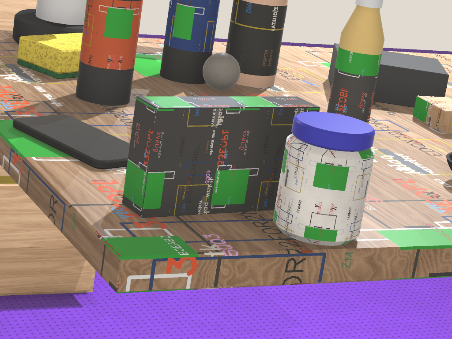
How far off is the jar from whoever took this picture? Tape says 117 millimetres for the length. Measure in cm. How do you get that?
Real size ≈ 11.7 cm (as stated)
Opposite edges: (312, 243), (336, 114)
Apparent size = √((336 − 312)² + (243 − 114)²) = 131 px
Focal length ≈ 1250 px
Depth = focal length × real size / apparent size = 1250 × 11.7 / 131 = 111.6 cm
